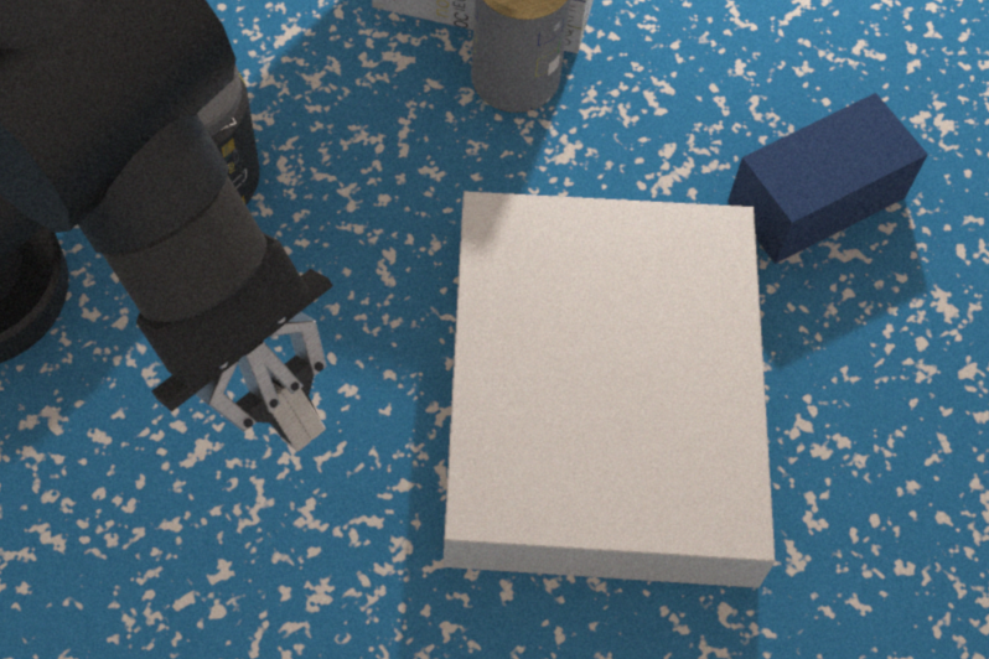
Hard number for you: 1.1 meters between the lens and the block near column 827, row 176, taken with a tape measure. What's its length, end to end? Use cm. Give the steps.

Depth = 110.0 cm (your figure)
Endpoints: (753, 213), (909, 135)
Size in the image = sqrt((909 - 753)^2 + (213 - 135)^2) = 174 px
Focal length ≈ 1550 px
True size = depth * size in the image / focal length = 110.0 * 174 / 1550 = 12.3 cm
